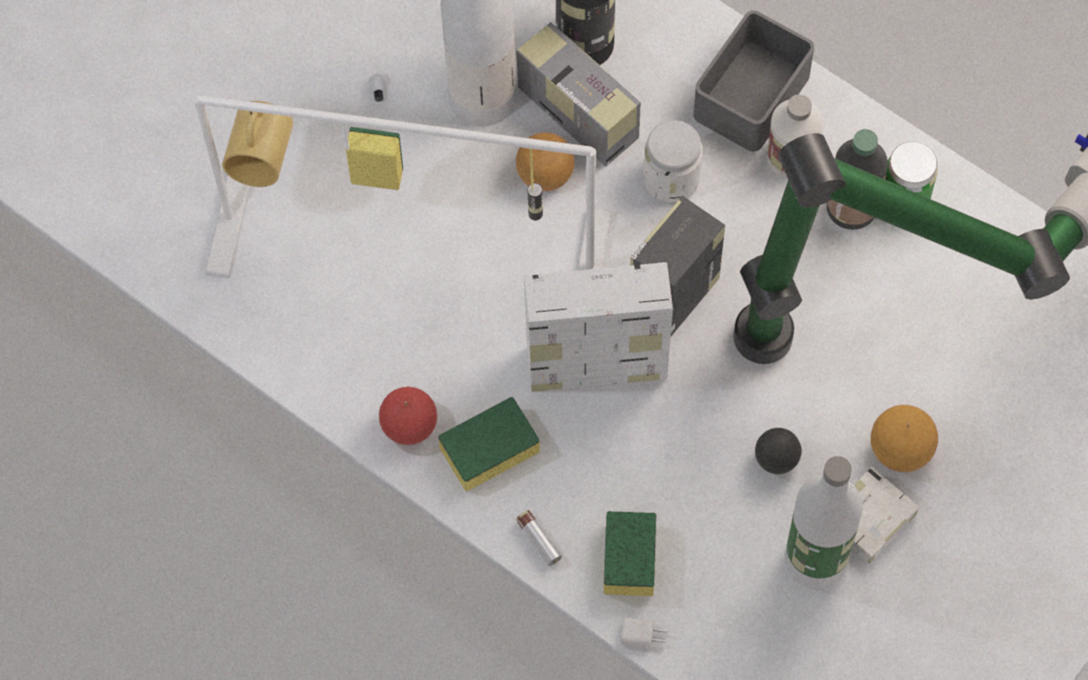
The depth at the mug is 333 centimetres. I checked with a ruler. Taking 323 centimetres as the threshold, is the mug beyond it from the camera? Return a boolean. true
